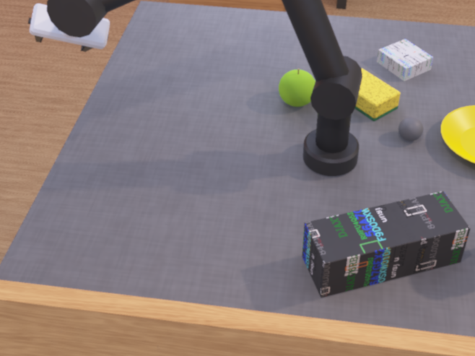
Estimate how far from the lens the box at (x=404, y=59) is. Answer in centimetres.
130 cm
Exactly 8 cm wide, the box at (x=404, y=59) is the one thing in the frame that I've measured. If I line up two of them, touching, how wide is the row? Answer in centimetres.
16 cm
